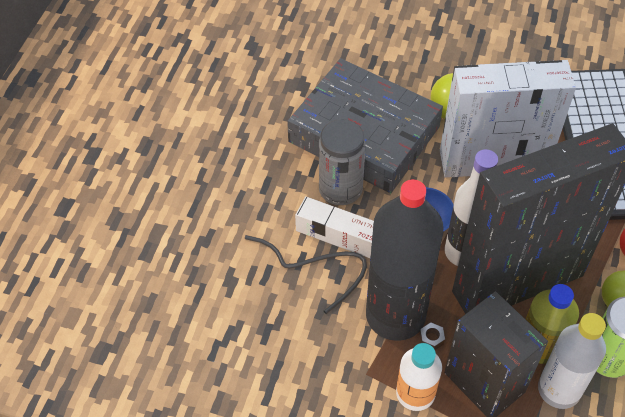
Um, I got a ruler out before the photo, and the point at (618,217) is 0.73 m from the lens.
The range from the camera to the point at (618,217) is 0.73 m.
